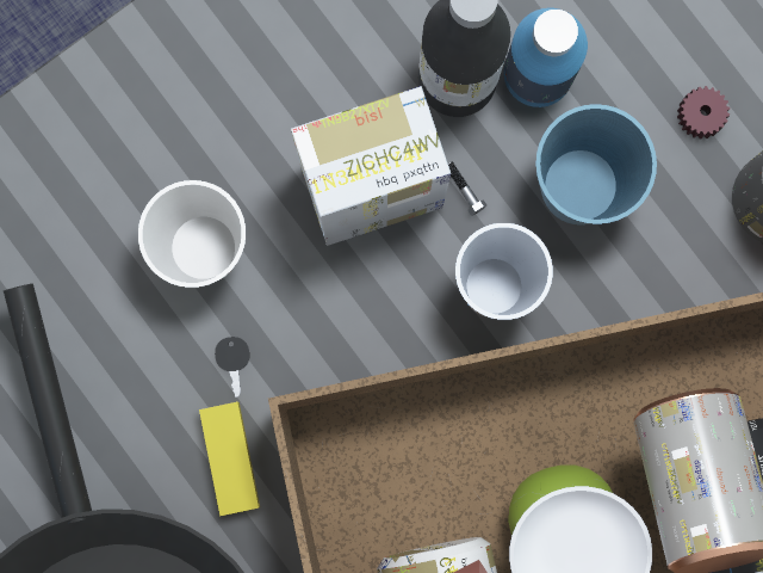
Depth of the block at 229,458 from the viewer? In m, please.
1.29m
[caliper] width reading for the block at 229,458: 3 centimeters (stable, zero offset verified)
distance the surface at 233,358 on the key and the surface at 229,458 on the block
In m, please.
0.08m
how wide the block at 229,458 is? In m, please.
0.03m
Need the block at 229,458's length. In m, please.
0.08m
